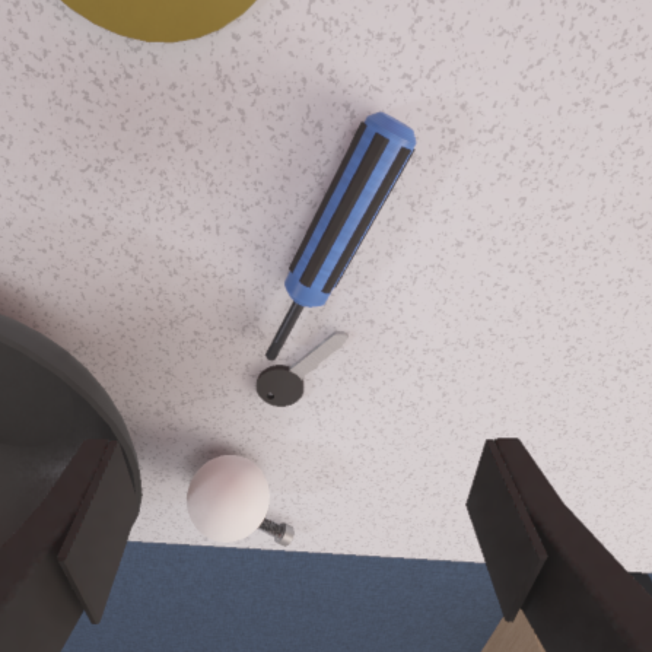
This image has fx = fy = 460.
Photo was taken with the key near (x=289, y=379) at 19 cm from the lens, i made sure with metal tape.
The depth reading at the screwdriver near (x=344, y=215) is 13.8 cm.
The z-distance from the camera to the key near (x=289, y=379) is 19 cm.
